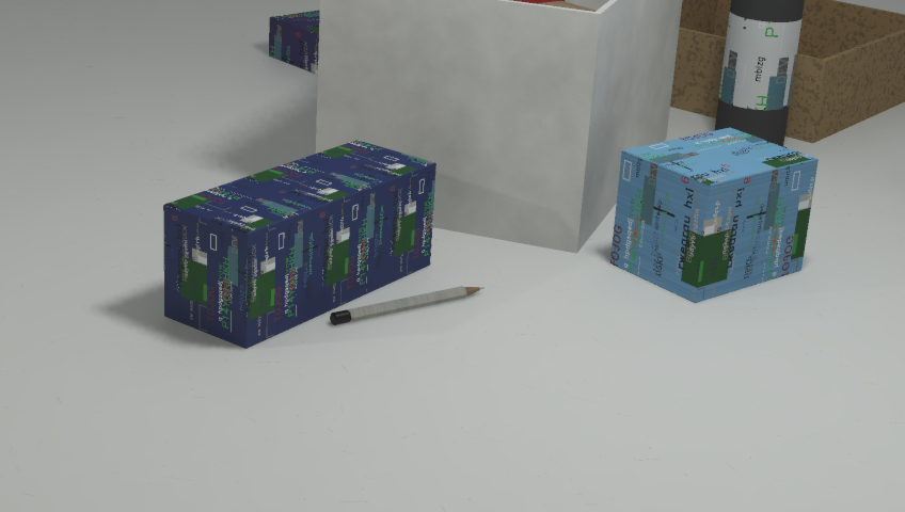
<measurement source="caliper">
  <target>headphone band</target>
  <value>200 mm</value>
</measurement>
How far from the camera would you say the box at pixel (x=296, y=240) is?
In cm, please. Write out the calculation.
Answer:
Actual size ≈ 9.8 cm
Edge pixels: (276, 168), (324, 311)
Size in pixels = √((324 − 276)² + (311 − 168)²) = 151 px
Focal length ≈ 1580 px
Distance from the camera = focal length × actual size / size in pixels = 1580 × 9.8 / 151 = 102.5 cm
